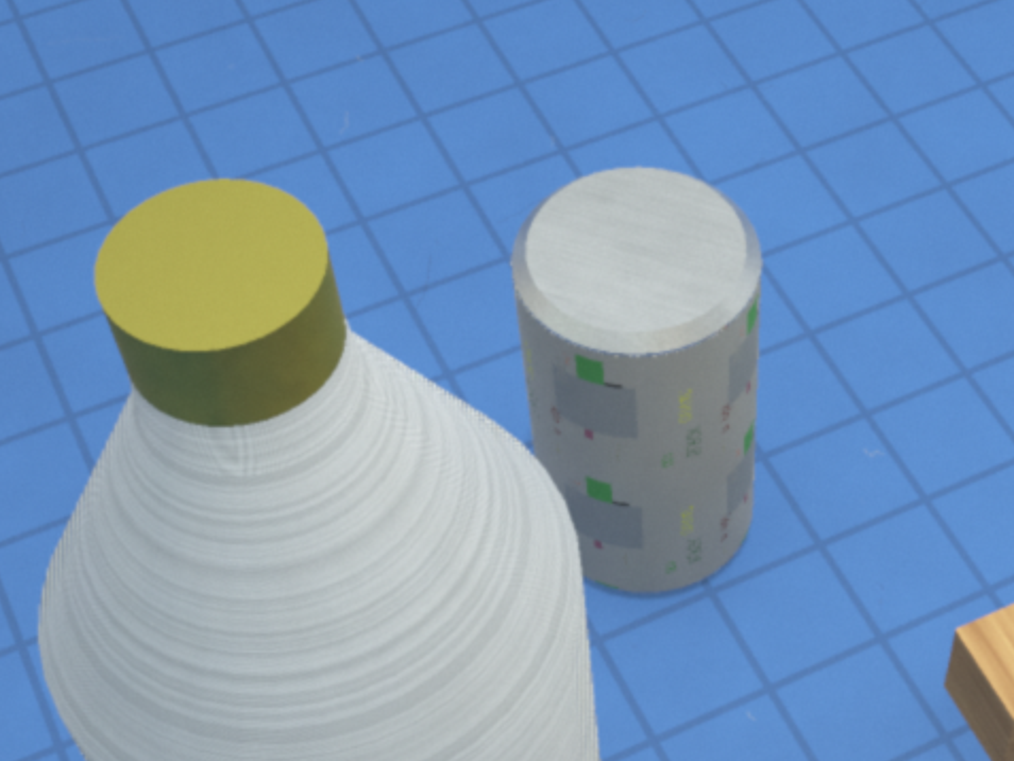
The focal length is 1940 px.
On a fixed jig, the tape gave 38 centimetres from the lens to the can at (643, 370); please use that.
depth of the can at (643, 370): 38 centimetres
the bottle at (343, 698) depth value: 21.7 centimetres
